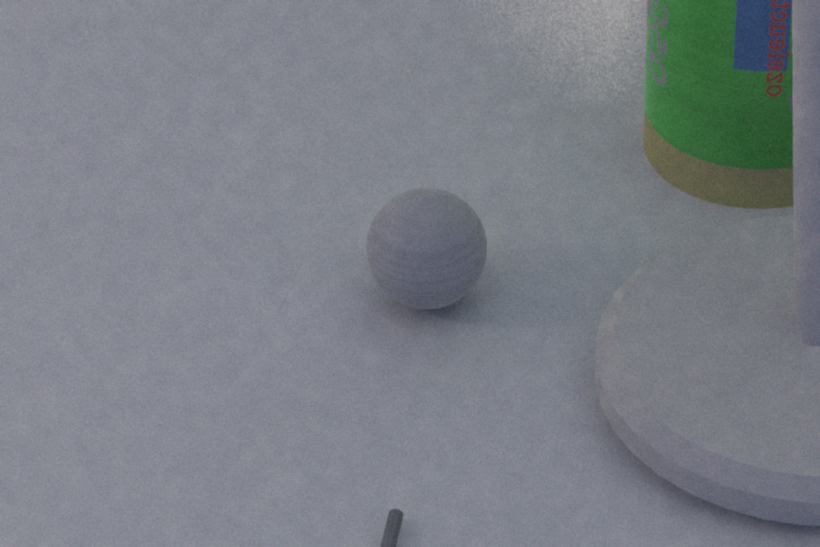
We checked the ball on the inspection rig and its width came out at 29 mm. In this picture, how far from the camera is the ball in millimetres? That's 674 millimeters.
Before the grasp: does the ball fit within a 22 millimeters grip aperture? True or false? false
